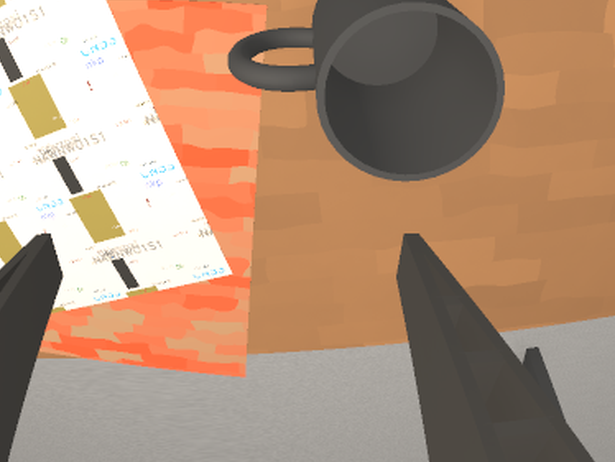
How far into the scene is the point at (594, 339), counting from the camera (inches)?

56

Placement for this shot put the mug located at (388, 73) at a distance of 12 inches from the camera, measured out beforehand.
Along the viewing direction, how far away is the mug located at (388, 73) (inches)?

12

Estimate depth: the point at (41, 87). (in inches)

12.2

